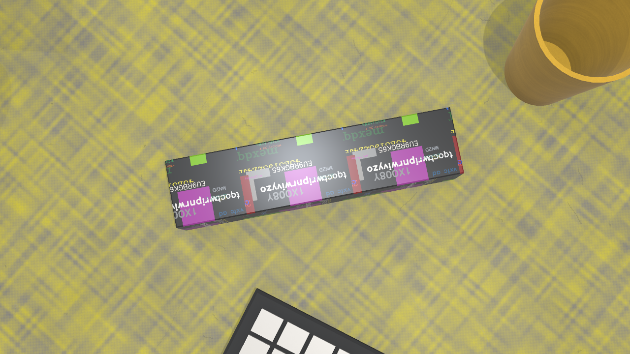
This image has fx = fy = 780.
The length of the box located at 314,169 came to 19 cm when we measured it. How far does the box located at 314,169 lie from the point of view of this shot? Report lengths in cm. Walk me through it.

Actual size ≈ 19.0 cm, as given
Edges: (170, 196), (457, 142)
Size in the image = √((457 - 170)² + (196 - 142)²) = 292 px
Depth = focal length · actual size / size in the image = 780 · 19.0 / 292 = 50.8 cm
